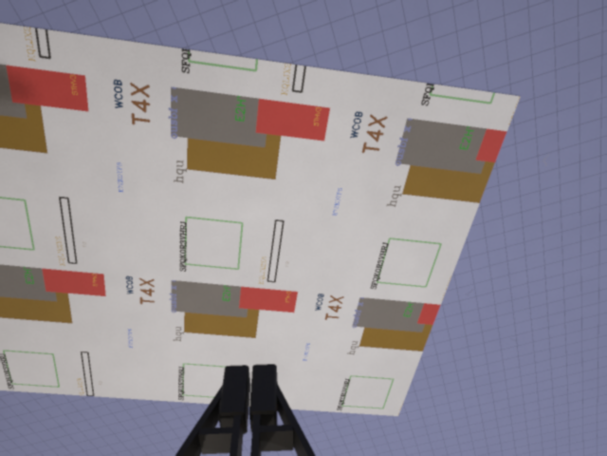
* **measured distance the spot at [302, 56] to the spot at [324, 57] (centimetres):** 0.9
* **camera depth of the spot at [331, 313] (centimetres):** 25.9
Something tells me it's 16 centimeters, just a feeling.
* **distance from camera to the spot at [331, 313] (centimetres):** 25.9
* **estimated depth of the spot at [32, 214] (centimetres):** 22.1
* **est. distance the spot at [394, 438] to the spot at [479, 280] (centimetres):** 13.7
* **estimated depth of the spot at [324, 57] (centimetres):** 18.9
